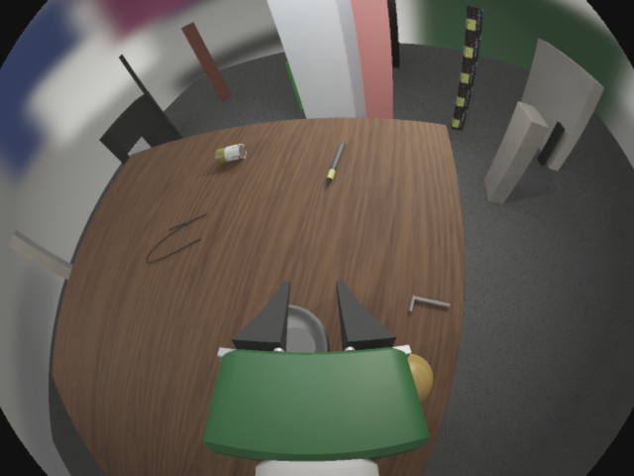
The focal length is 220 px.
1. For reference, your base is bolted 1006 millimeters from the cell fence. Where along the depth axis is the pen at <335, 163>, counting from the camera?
359 millimeters.
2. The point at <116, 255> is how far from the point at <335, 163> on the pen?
587 millimeters.
